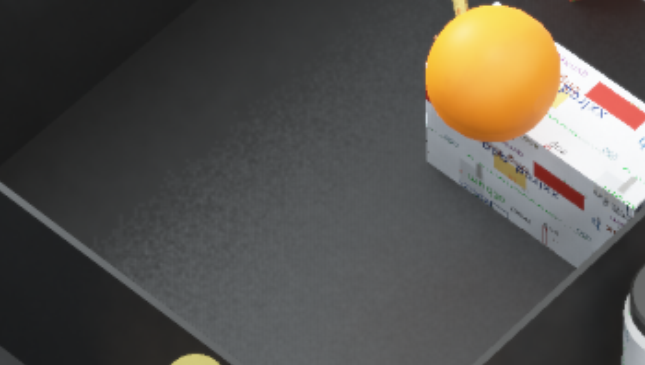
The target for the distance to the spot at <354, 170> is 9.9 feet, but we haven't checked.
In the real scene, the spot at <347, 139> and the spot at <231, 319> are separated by 0.5 feet, point to point.
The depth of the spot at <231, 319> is 9.8 feet.
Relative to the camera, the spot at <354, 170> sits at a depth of 10 feet.
